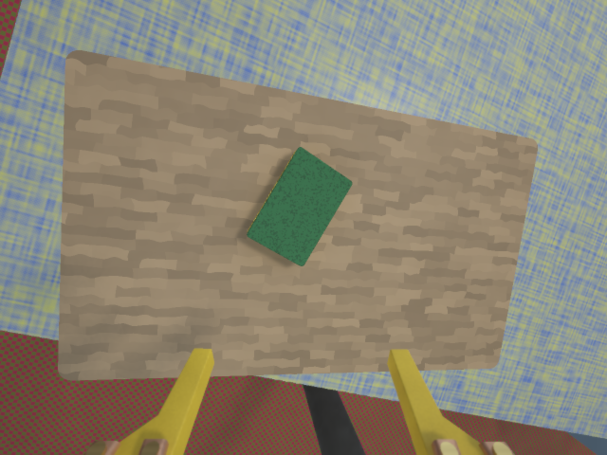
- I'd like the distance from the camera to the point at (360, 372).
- 0.338 metres
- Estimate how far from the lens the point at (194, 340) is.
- 0.292 metres
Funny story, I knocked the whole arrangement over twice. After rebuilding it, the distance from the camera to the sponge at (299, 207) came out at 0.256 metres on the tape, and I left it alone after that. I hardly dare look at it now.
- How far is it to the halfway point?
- 0.128 metres
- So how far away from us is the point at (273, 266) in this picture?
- 0.282 metres
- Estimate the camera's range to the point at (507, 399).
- 0.37 metres
